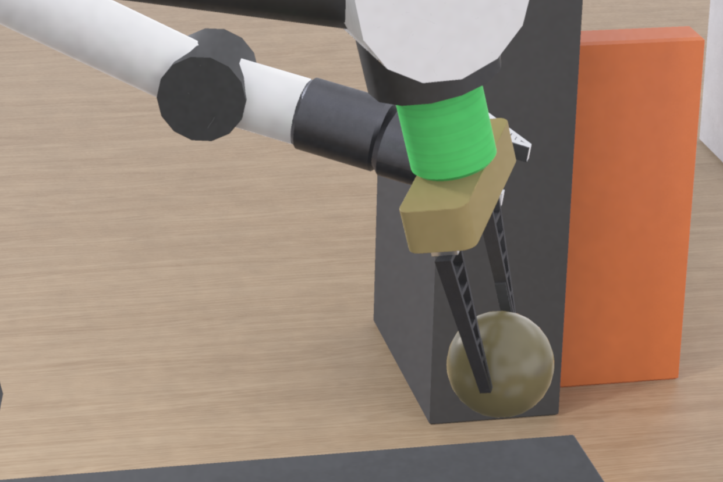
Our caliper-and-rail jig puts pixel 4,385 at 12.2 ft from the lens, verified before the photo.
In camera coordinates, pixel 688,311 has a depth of 13.2 ft.
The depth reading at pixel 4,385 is 12.2 ft.
